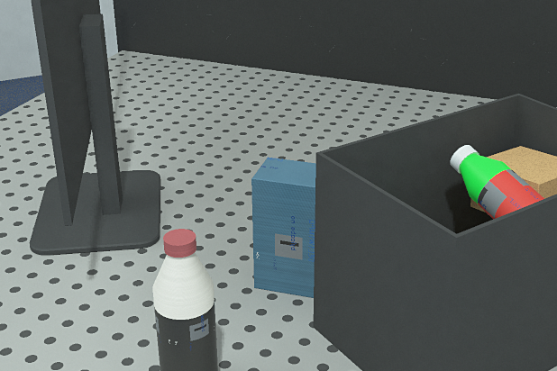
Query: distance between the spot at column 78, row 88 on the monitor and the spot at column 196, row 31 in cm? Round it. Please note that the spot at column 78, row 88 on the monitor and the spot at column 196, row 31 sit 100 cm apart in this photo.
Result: 100 cm
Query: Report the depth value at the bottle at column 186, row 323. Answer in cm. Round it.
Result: around 97 cm
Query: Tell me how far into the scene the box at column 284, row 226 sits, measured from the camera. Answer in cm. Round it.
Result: around 119 cm
